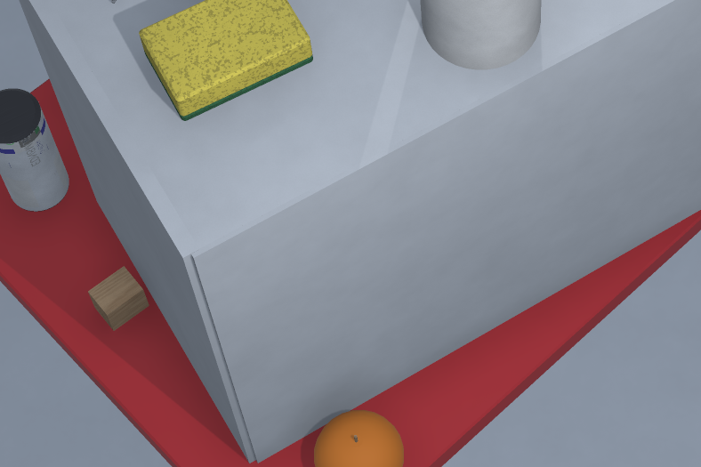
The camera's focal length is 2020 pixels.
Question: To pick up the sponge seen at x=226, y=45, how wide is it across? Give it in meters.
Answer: 0.07 m

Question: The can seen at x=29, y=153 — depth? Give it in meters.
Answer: 1.71 m

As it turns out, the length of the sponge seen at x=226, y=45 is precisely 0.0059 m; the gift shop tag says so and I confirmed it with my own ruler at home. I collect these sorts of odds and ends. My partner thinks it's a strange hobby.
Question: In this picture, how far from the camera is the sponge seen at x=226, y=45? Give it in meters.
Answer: 1.39 m

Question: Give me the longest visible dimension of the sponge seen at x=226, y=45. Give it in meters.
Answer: Roughly 0.1 m. The 0.0059 m figure must have the wrong number or unit.

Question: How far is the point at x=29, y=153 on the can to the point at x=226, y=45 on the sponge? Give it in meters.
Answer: 0.39 m

